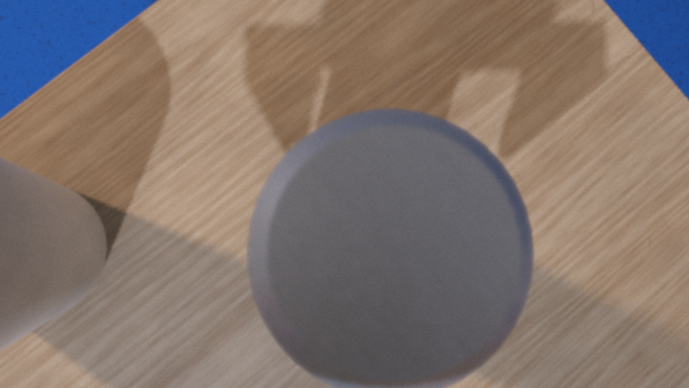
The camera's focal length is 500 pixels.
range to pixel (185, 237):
217 mm
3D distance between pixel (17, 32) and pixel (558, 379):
1228 mm
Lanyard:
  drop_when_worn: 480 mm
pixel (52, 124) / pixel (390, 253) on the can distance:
192 mm
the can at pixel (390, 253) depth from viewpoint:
87 mm
